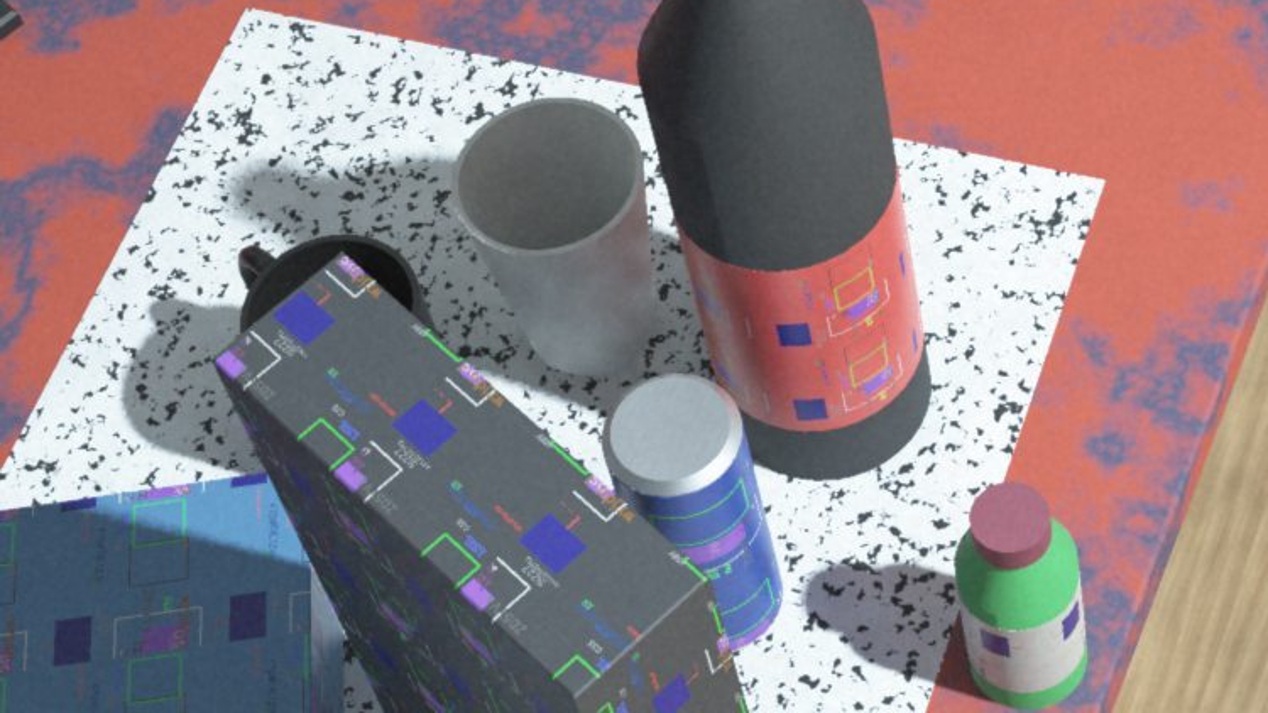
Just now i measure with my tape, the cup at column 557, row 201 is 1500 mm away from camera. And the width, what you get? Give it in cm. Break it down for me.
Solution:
Depth ≈ 150.0 cm, as given
Edge pixels: (474, 243), (648, 229)
Size in the image = √((648 − 474)² + (243 − 229)²) = 175 px
Focal length ≈ 3290 px
True size = depth × size in the image / focal length = 150.0 × 175 / 3290 = 8.0 cm
